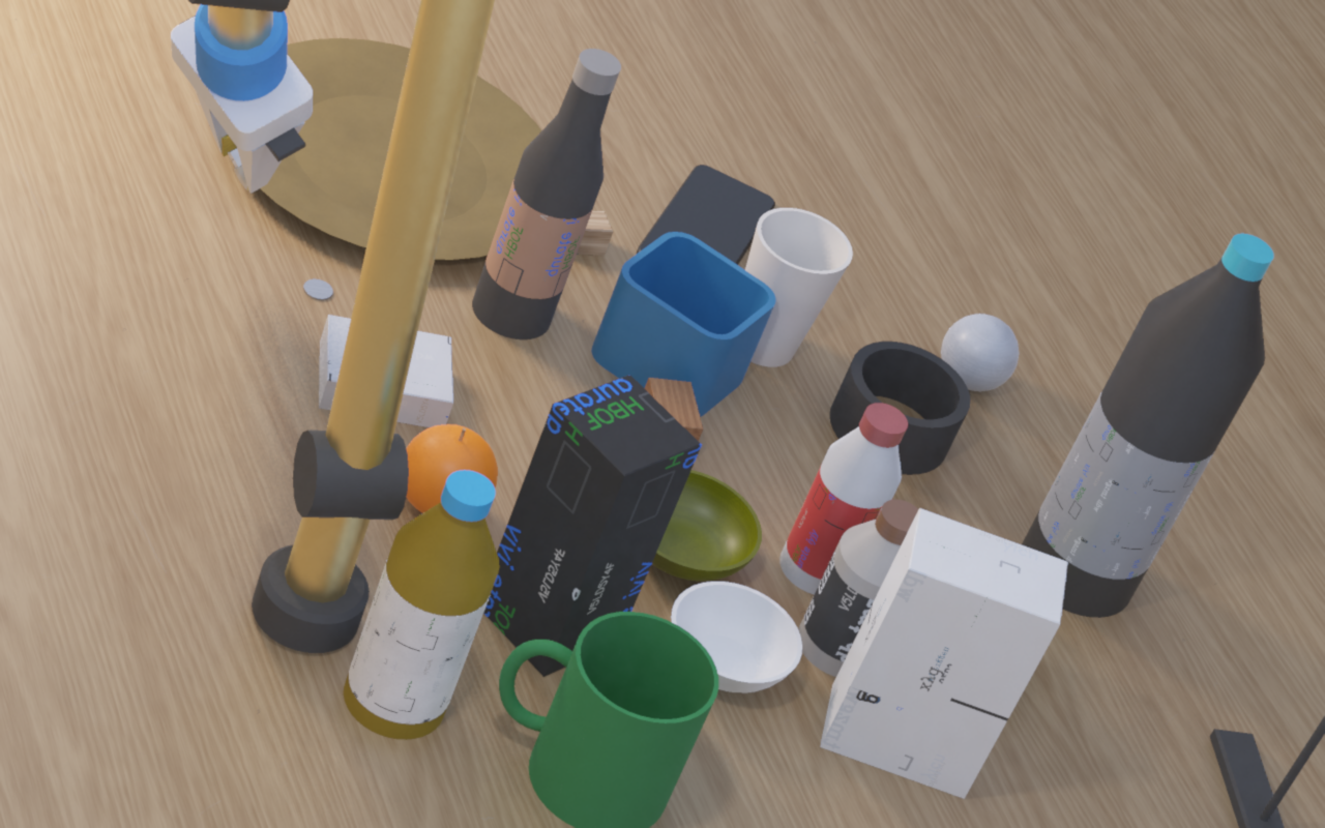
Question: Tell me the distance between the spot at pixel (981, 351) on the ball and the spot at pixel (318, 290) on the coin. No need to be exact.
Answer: About 50 centimetres.

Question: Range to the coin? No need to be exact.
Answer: About 222 centimetres.

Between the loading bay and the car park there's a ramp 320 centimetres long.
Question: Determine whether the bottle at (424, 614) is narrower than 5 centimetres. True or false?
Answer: False.

